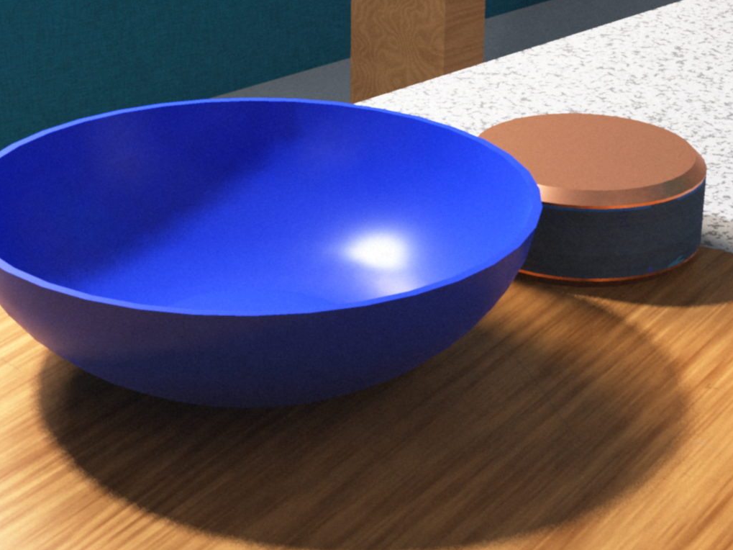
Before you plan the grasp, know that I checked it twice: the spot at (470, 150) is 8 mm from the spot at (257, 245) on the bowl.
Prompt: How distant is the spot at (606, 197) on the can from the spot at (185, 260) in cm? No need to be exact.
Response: 14 centimeters

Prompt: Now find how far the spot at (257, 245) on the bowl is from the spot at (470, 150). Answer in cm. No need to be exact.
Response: Roughly 8 centimeters. The 8 mm figure must have the wrong number or unit.

